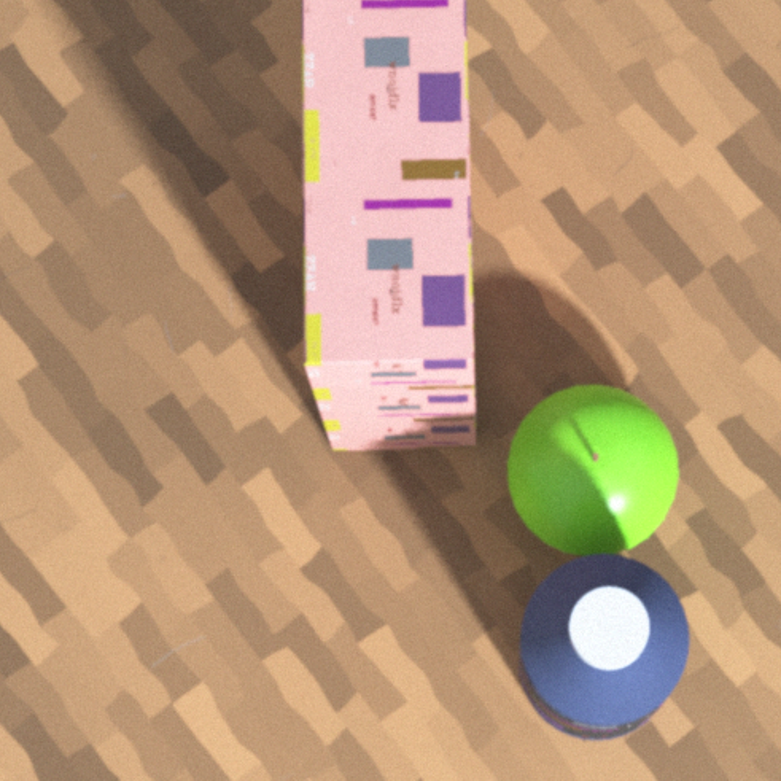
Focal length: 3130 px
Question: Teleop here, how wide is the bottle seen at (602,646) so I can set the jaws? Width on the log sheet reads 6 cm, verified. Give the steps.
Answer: Actual size ≈ 6.0 cm, as given
There's nothing to calculate: the width is 6.0 cm.
